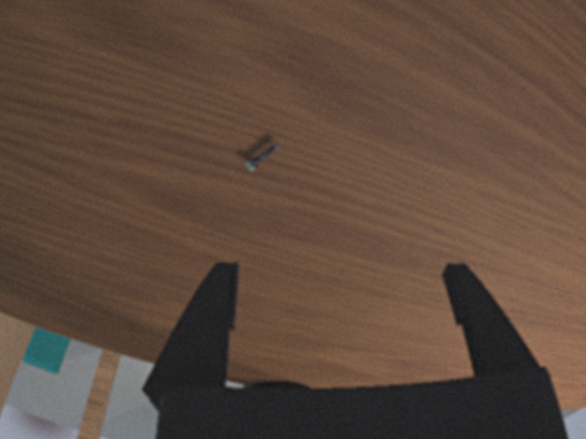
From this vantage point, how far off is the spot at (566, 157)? 0.227 m
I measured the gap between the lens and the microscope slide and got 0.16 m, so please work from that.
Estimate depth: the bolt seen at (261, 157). 0.225 m
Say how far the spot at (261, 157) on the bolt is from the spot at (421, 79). 0.1 m
